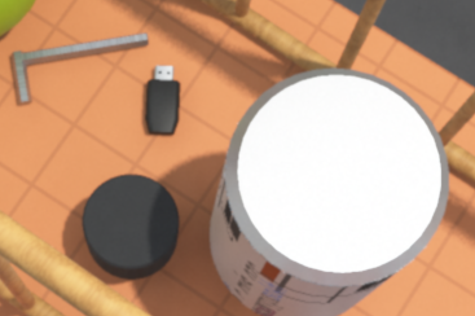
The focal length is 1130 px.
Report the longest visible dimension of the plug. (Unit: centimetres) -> 3
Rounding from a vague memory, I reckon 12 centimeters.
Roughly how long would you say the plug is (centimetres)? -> 3
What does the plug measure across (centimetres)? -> 1.4
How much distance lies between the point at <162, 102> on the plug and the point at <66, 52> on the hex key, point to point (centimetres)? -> 4.7
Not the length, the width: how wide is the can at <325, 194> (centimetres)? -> 7.2
